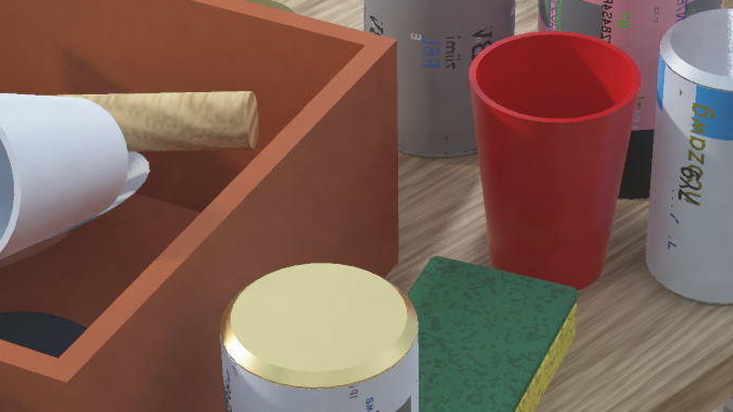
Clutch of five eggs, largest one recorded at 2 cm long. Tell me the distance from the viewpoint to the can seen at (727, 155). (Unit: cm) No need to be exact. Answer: 100 cm
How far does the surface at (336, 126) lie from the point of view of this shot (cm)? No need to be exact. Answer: 98 cm
